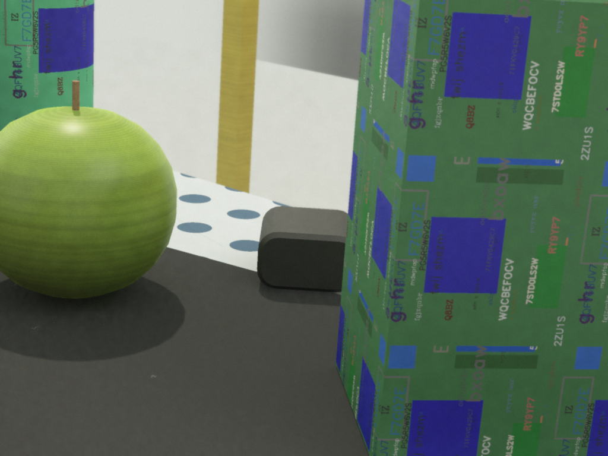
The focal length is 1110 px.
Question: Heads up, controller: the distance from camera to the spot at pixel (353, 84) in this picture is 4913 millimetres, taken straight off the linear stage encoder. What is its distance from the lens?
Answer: 4913 millimetres

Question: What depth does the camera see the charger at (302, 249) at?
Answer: 363 millimetres

